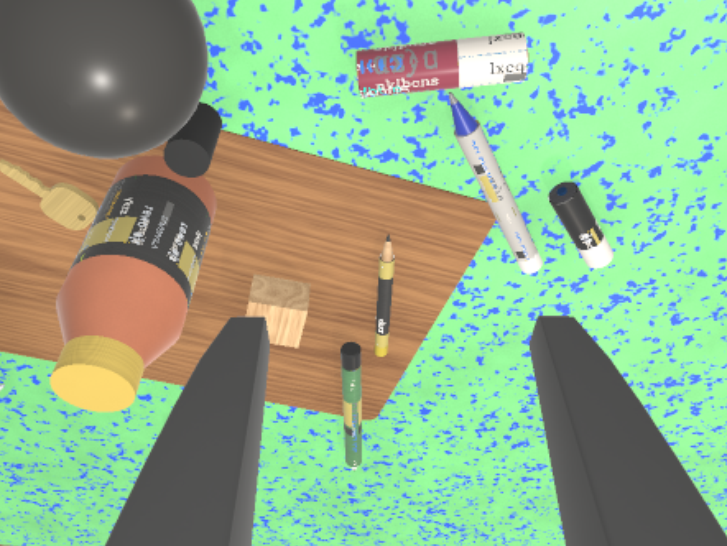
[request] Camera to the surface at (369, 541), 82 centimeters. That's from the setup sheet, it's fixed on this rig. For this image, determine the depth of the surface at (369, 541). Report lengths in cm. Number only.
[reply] 82
